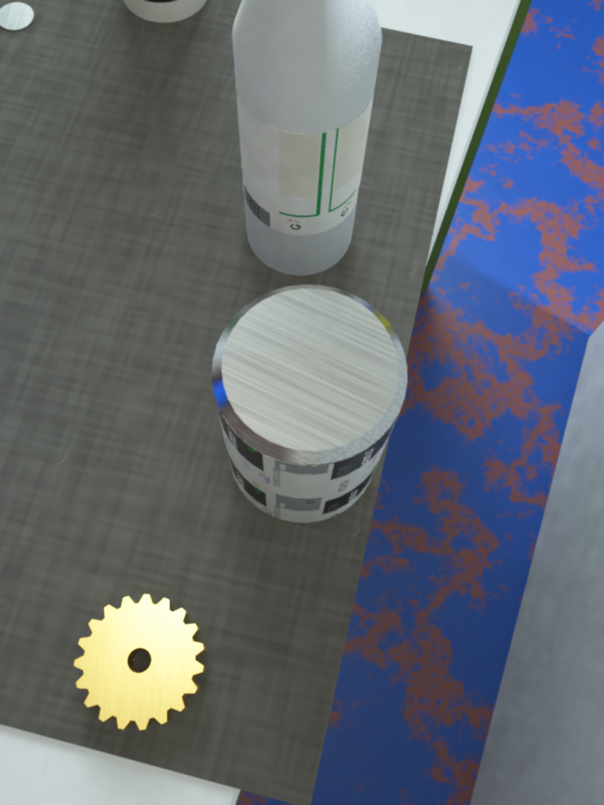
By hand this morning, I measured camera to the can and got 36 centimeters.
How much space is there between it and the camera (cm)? 36 centimeters
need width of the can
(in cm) 9.2 centimeters
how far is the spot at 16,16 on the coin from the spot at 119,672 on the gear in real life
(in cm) 52.3 centimeters
